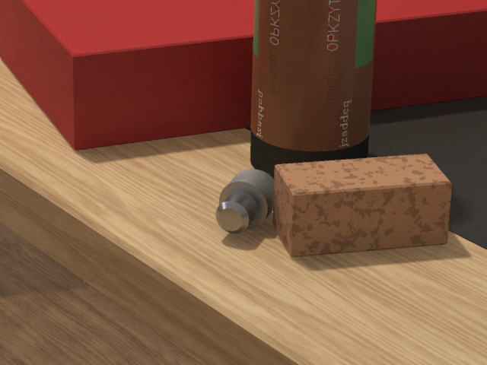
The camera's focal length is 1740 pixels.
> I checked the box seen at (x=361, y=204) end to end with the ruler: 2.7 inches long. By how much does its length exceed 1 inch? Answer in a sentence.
That would be 1.7 inches.
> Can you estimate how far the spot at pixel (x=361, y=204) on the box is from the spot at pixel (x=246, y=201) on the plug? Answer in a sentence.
The distance from the spot at pixel (x=246, y=201) on the plug to the spot at pixel (x=361, y=204) on the box is 1.8 inches.
